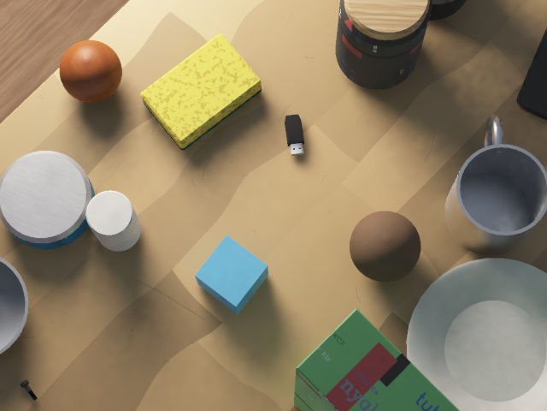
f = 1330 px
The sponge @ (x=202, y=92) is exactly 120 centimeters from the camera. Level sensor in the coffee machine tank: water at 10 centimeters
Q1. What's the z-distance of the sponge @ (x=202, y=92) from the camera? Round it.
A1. 120 centimeters

